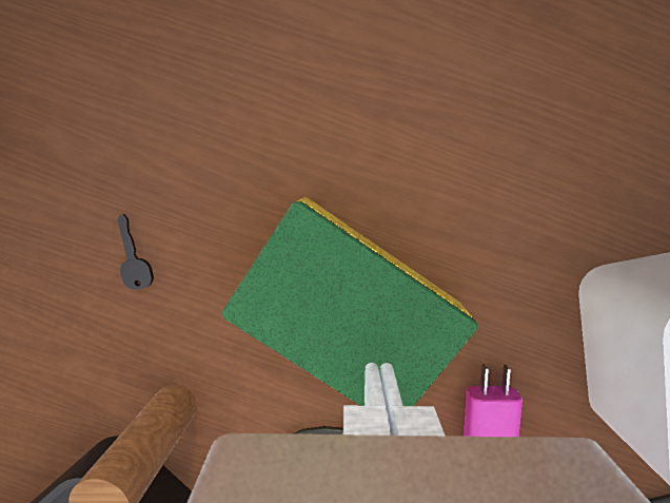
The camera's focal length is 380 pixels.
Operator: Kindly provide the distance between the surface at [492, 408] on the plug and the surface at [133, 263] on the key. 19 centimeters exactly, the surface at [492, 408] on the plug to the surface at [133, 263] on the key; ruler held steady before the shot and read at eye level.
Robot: It comes to 19 centimeters.
